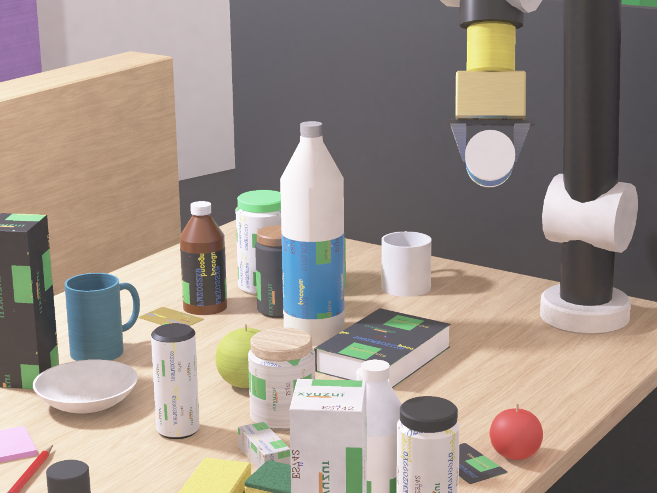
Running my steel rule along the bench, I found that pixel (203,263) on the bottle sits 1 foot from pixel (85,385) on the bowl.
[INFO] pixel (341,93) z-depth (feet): 8
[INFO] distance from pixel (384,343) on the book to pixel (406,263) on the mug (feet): 1
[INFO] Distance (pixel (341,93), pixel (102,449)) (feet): 3
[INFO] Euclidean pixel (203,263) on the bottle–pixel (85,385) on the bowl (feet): 1
